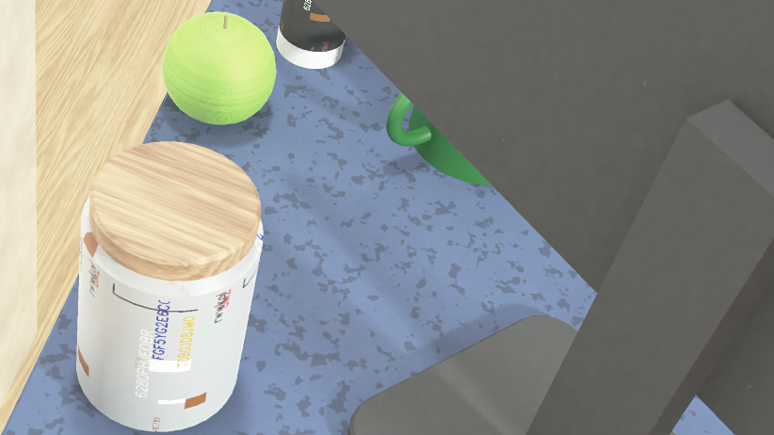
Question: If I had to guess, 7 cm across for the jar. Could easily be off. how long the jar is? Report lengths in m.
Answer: 0.154m.

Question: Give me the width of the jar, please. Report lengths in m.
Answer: 0.084m.

